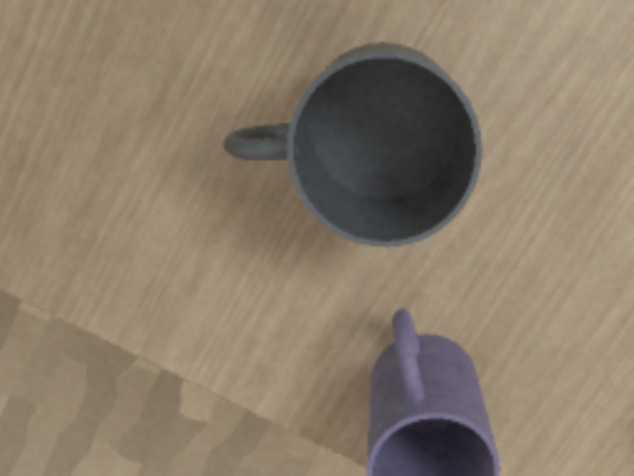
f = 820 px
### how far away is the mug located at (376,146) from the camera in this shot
Somewhere near 47.9 cm.

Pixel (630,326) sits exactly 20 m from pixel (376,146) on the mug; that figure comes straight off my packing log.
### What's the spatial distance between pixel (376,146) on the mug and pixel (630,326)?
20 m can't be right. It looks like about 19.8 cm.

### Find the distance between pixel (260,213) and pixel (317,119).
About 6.6 cm apart.

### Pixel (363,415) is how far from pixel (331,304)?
Close to 8 cm.

